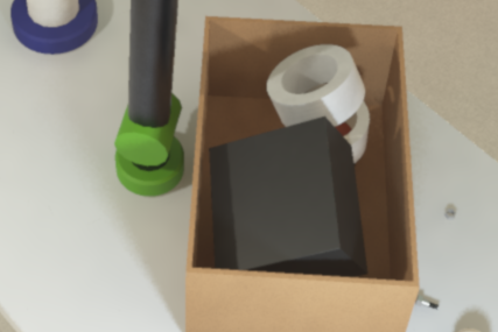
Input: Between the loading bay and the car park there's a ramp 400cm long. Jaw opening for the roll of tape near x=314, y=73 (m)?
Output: 0.11
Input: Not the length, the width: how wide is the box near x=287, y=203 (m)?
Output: 0.17
